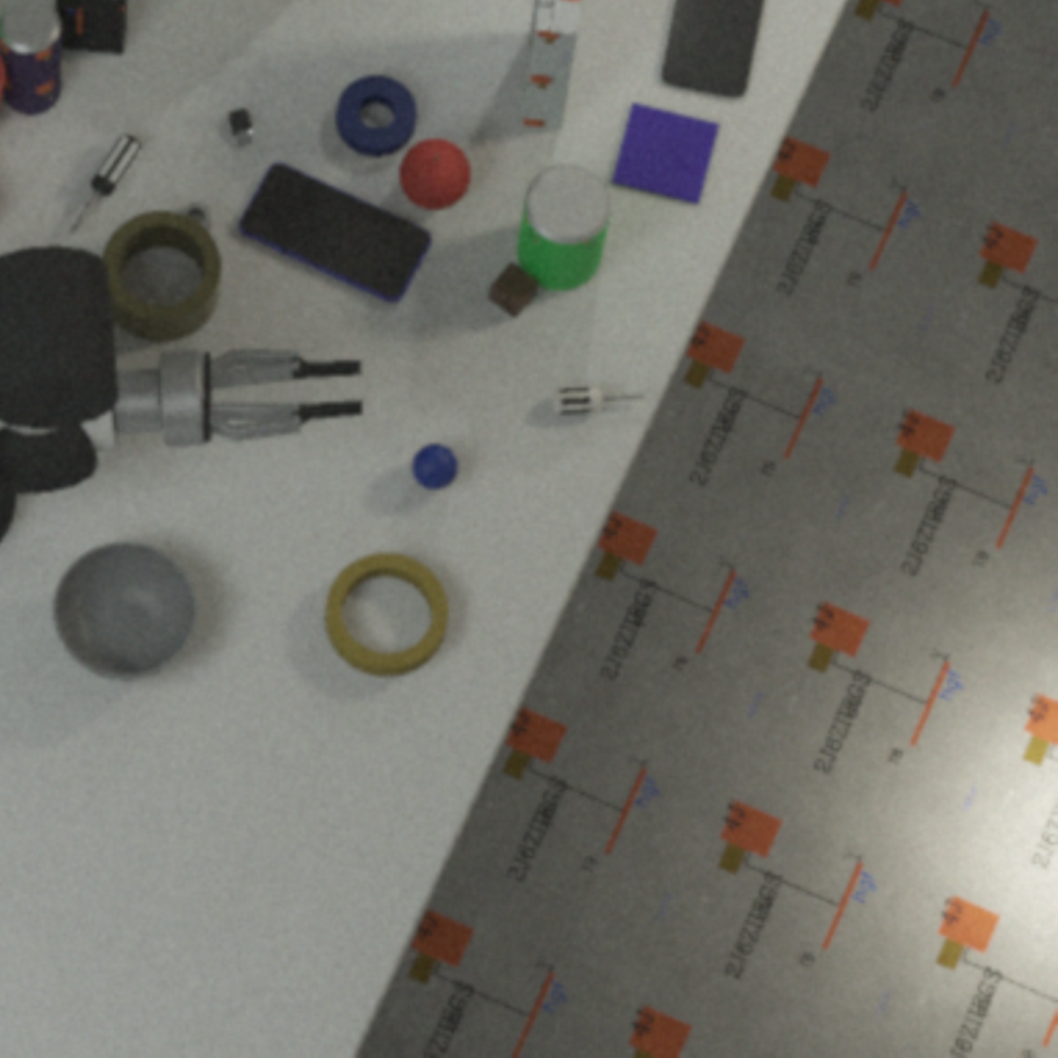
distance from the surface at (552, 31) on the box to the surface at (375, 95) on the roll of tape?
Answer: 0.22 m
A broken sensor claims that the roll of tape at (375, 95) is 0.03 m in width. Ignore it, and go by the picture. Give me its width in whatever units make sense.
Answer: 0.07 m
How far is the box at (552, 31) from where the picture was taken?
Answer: 4.48 m
